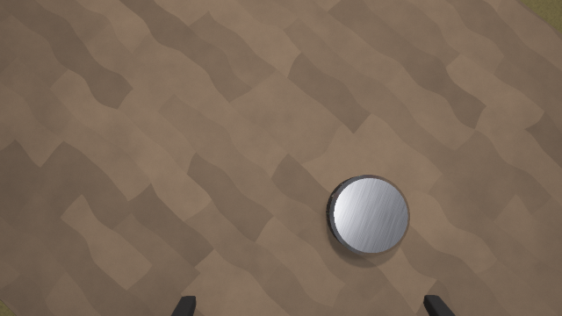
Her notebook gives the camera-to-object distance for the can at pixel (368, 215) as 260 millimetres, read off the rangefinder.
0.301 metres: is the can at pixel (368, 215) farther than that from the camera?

nope

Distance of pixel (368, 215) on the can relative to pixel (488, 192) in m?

approximately 0.12 metres

